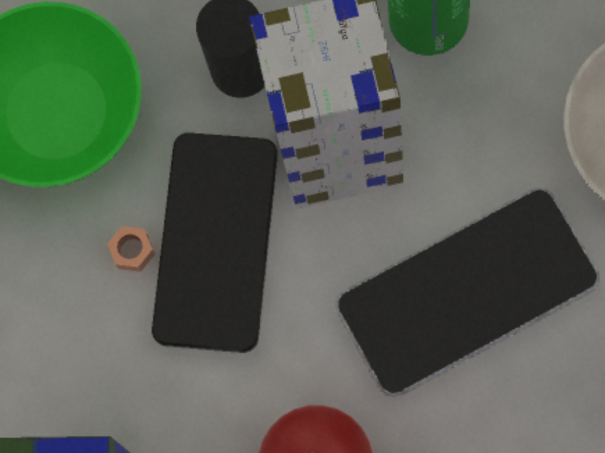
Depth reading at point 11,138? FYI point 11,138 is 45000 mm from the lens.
About 1245 mm, going by the photo. Is 45000 mm a typo?
